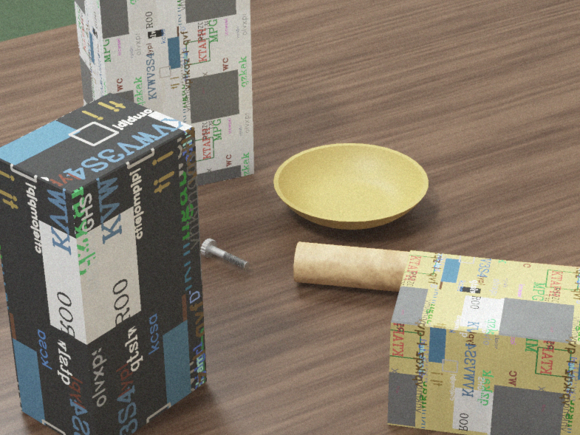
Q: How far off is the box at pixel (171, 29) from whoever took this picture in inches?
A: Around 38.8 in.
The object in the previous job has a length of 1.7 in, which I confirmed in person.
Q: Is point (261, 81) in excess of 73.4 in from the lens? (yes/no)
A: No.
